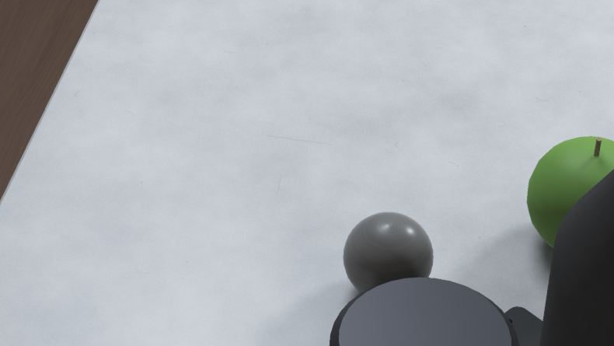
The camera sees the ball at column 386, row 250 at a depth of 88.8 centimeters.
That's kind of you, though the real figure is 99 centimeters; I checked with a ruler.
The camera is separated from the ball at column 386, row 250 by 99 centimeters.
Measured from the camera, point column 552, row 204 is 101.5 centimeters away.
